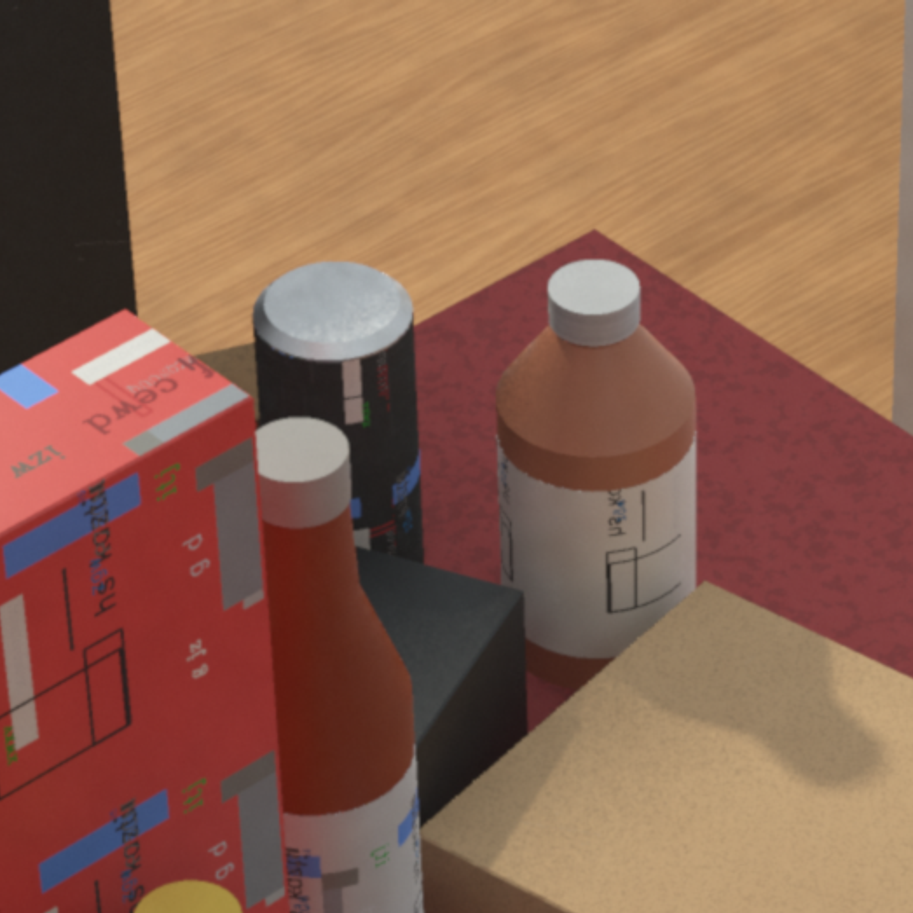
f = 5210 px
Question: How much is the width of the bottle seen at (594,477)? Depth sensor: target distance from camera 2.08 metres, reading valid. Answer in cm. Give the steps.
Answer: Distance ≈ 208.0 cm (your figure)
Endpoints: (498, 474), (693, 474)
Apparent span = 693 − 498 = 195 px
Real span = distance × apparent span / focal length = 208.0 × 195 / 5210 = 7.8 cm
